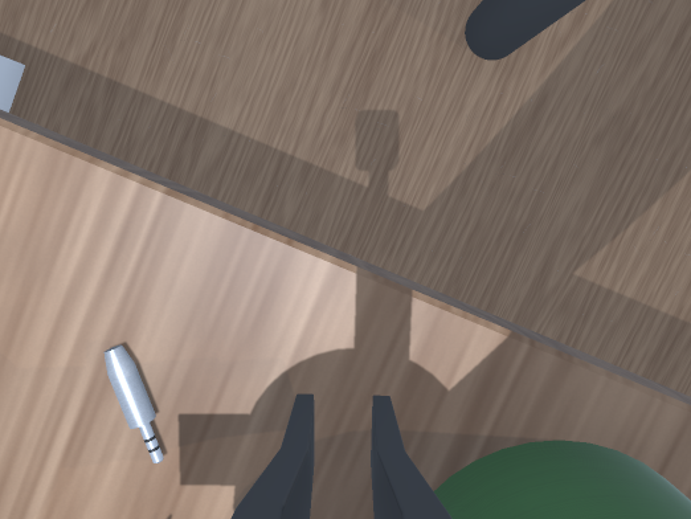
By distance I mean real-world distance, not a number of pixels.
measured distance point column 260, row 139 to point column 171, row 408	774 mm
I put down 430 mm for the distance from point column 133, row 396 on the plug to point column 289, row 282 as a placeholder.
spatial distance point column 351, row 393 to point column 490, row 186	805 mm
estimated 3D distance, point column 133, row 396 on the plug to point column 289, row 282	59 mm
